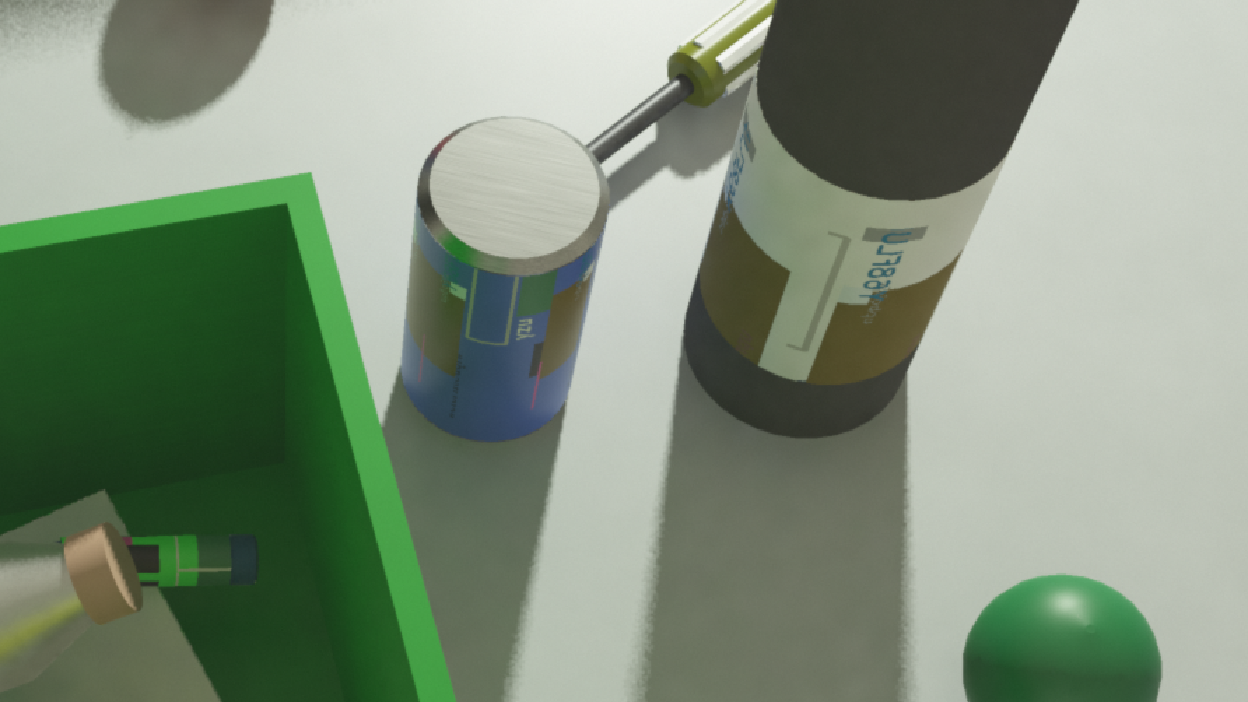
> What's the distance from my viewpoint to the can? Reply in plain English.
Approximately 30.8 inches.
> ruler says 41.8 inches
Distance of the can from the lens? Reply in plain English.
It's 41.8 inches, as stated.
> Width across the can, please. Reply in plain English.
3.4 inches
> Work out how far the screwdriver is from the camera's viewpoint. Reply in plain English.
Depth: 50.2 inches.
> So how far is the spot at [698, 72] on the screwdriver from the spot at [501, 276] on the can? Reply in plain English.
11.1 inches
